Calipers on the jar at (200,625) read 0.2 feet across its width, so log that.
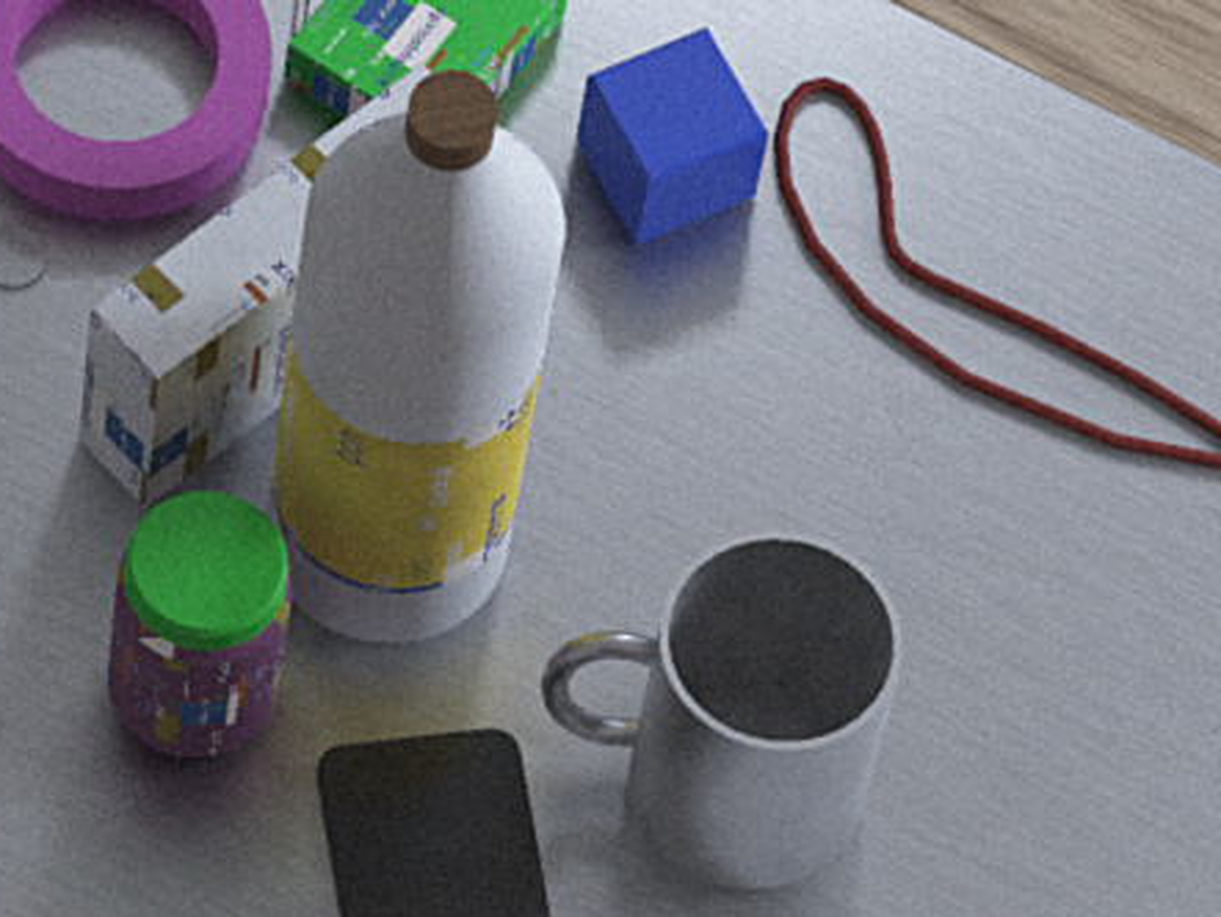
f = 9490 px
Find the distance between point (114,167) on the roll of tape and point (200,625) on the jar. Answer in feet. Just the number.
0.8
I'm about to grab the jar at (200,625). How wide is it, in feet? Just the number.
0.2
